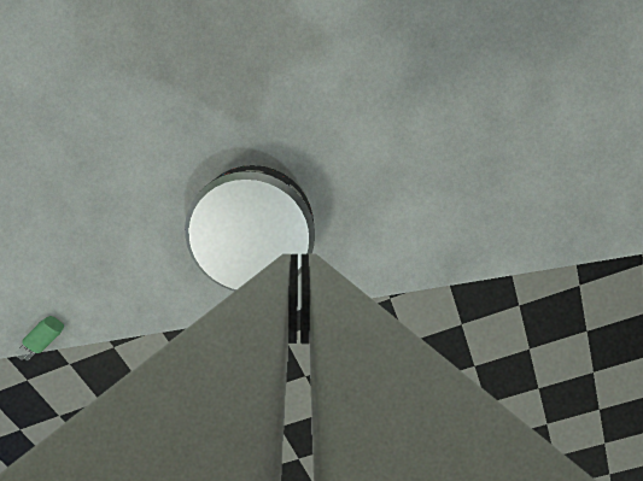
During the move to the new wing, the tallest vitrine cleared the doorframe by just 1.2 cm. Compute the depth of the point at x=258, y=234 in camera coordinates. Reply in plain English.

The camera is 20.5 cm from the point at x=258, y=234.

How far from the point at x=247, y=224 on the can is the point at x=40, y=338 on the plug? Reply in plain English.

Just about 20.8 cm.

